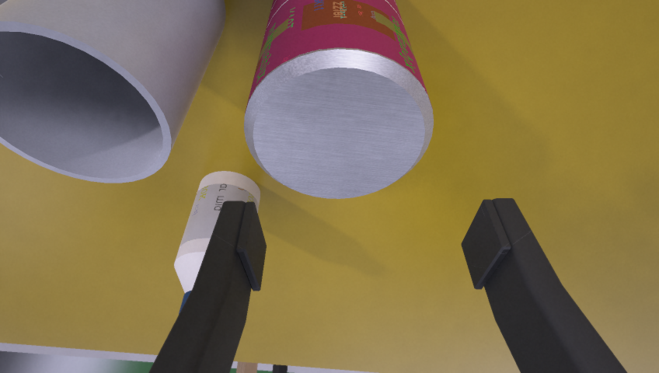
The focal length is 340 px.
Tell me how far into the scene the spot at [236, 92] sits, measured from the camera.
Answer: Around 0.242 metres.
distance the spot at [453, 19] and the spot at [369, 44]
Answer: Around 0.123 metres.
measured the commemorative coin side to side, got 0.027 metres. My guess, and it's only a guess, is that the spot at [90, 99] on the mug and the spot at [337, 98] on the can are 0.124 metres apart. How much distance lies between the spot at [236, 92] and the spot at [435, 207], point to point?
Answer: Around 0.219 metres.
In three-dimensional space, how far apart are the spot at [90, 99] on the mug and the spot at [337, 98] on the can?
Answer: Around 0.131 metres.
